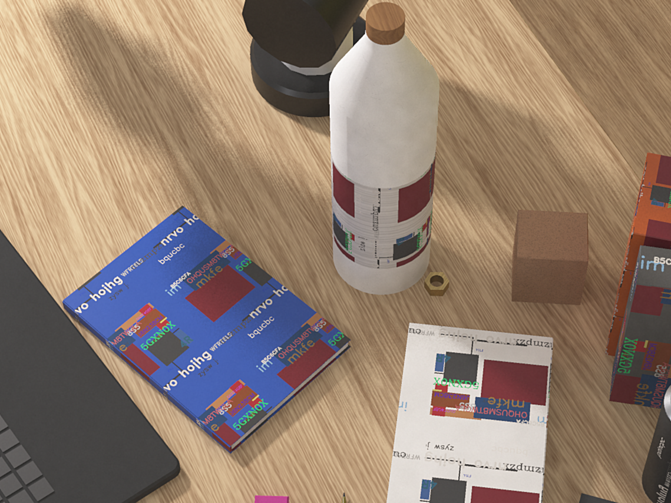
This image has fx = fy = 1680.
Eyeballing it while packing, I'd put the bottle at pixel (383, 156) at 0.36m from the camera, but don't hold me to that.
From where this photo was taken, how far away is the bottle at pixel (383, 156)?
1.34m
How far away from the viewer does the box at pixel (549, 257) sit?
1.44m
